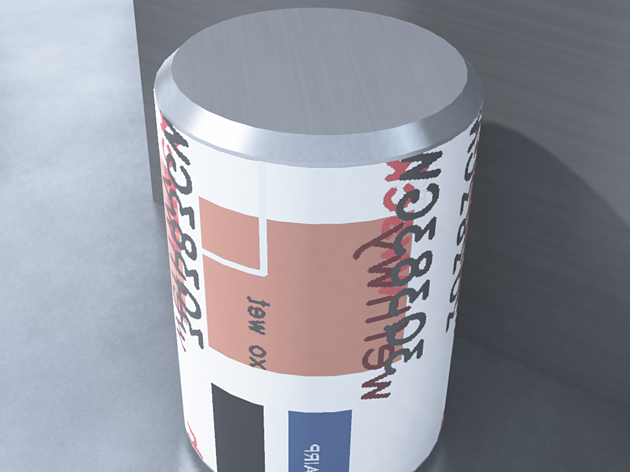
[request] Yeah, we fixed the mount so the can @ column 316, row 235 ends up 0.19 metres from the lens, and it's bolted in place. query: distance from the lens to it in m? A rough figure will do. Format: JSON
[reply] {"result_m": 0.19}
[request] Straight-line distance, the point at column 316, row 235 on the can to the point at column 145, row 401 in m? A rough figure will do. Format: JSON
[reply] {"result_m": 0.11}
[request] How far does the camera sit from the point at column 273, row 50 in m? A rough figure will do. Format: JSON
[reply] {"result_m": 0.21}
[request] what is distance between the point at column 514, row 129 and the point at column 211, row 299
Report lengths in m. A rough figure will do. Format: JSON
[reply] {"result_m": 0.09}
